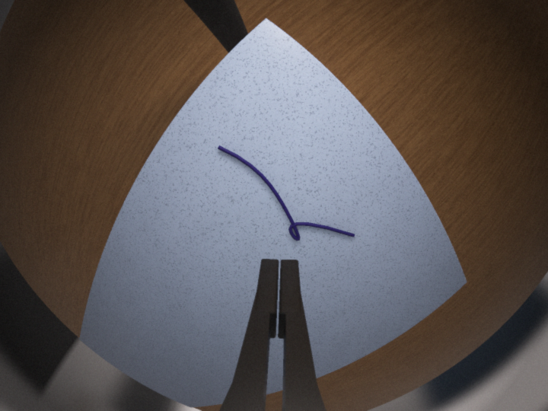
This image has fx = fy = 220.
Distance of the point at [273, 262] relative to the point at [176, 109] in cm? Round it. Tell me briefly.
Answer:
Estimated: 117 centimeters.
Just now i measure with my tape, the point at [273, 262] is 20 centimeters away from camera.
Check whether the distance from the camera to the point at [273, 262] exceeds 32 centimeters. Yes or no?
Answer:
No
